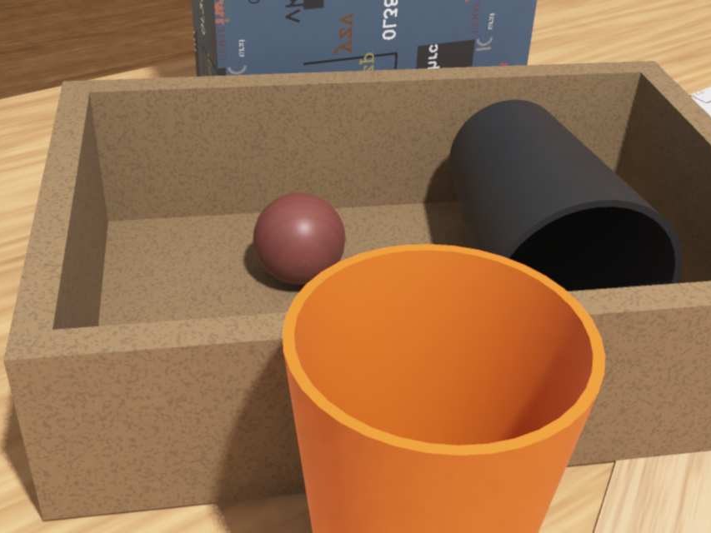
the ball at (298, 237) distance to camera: 41.1 centimetres.
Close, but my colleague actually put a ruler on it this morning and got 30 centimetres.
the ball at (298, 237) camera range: 30 centimetres.
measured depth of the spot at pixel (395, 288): 20.3 centimetres.
